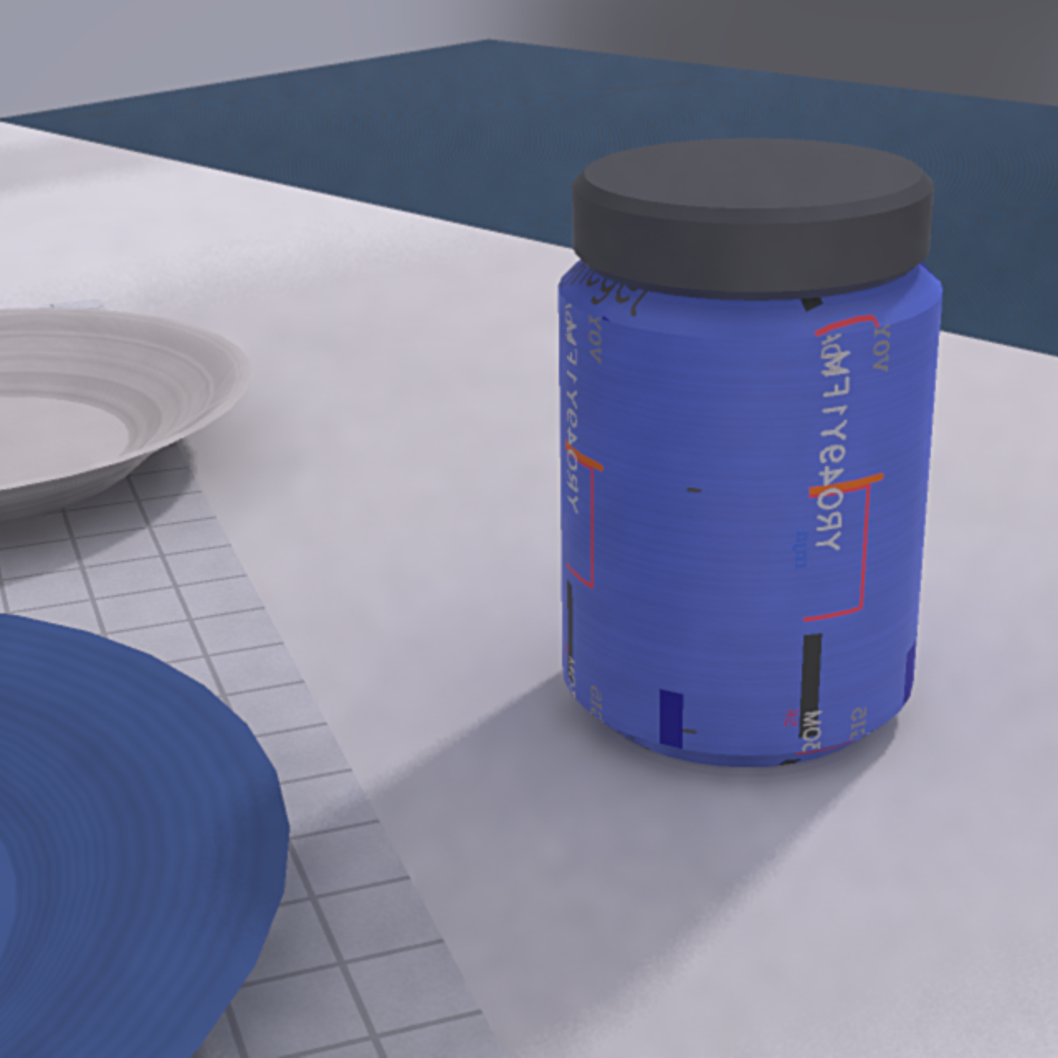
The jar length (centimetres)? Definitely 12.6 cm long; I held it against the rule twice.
The stated value is 12.6 cm.
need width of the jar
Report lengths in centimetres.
7.1 cm
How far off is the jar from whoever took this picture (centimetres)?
32.9 cm.
